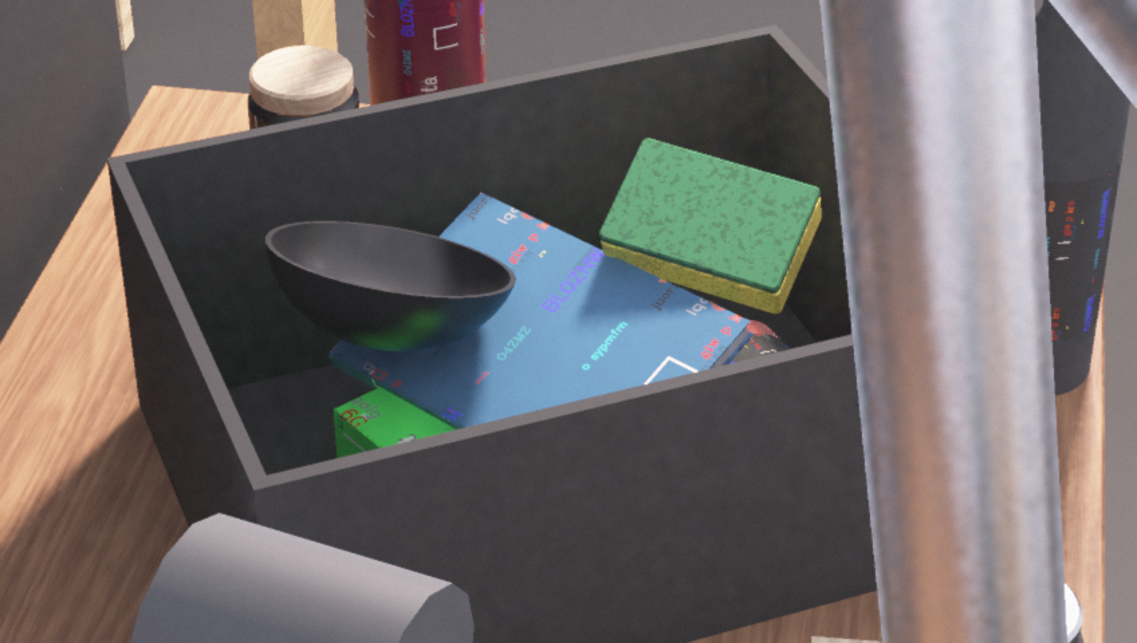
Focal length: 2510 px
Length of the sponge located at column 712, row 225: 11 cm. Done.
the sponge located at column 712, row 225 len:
11 cm.
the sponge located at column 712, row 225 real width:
7 cm.
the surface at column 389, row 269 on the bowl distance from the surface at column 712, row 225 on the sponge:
19 cm.
